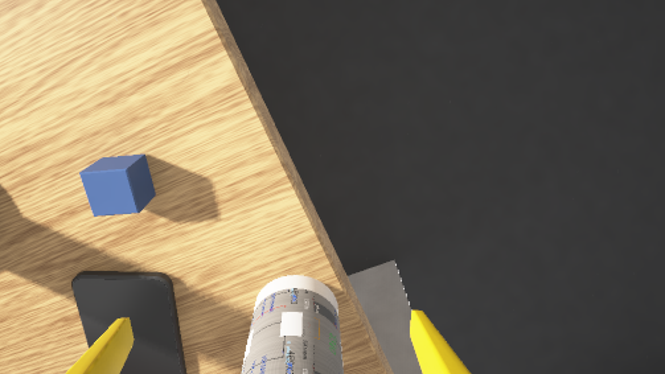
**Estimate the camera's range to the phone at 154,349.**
0.29m

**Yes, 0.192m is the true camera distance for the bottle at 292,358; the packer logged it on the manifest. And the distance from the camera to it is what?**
0.192m

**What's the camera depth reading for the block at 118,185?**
0.199m

